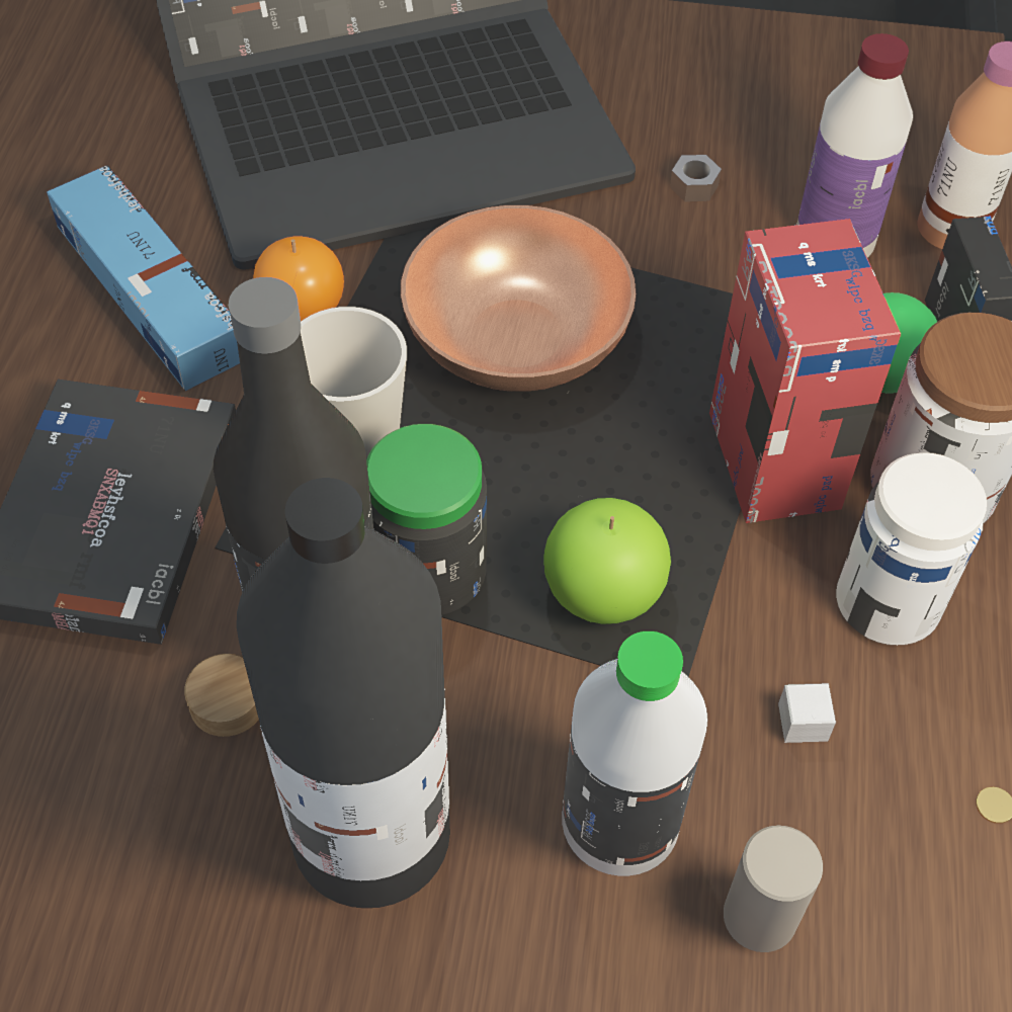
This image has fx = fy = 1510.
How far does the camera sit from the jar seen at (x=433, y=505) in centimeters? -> 83.5 centimeters
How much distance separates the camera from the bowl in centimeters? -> 106.7 centimeters
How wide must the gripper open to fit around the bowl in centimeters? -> 15.6 centimeters
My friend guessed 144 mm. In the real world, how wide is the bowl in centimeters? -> 15.6 centimeters
